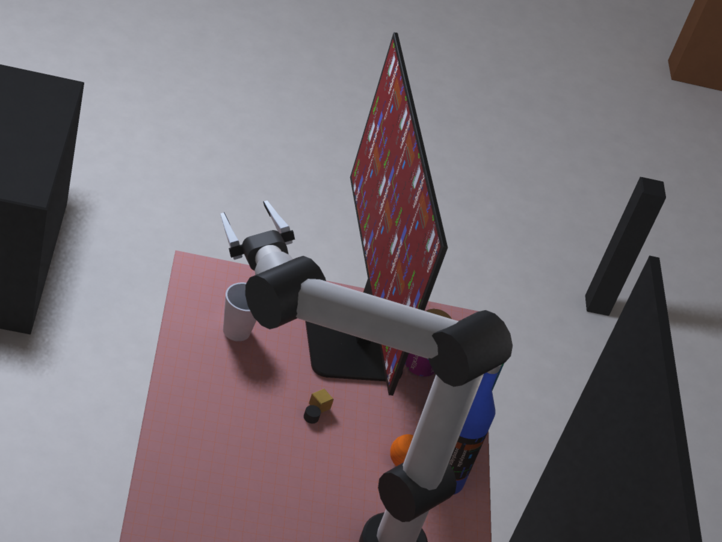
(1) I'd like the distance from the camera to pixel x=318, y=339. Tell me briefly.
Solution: That's 2.85 metres.
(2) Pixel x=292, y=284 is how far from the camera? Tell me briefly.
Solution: About 2.27 metres from the camera.
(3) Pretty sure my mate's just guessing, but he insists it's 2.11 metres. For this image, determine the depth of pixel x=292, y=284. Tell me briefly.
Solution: It's about 2.27 metres away.
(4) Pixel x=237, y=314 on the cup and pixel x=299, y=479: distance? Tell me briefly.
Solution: Roughly 0.33 metres.
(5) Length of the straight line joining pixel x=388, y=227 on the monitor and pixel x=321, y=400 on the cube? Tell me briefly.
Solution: 0.32 metres
